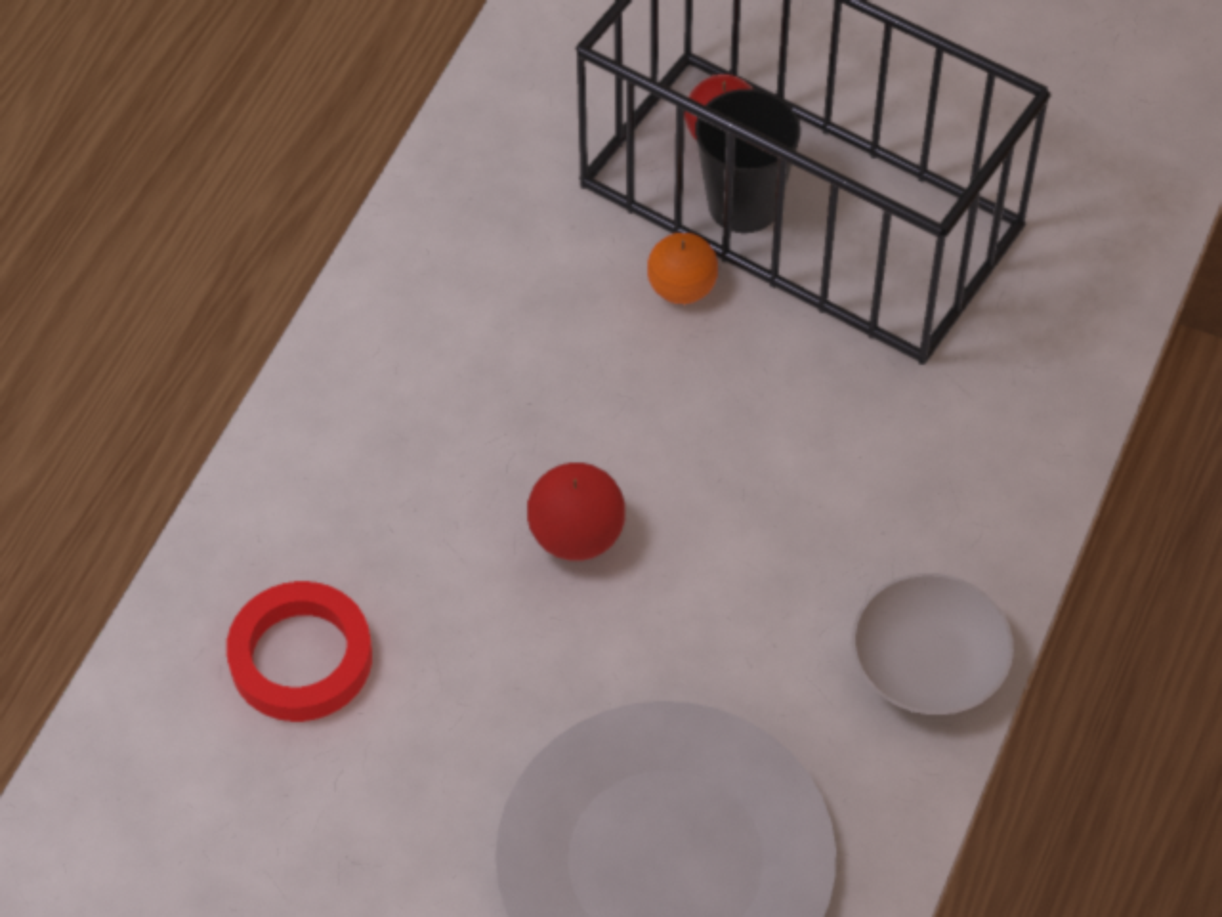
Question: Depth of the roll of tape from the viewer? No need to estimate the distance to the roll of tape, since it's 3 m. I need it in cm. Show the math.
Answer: Distance ≈ 300.0 cm (given)
Answer: 300.0 cm
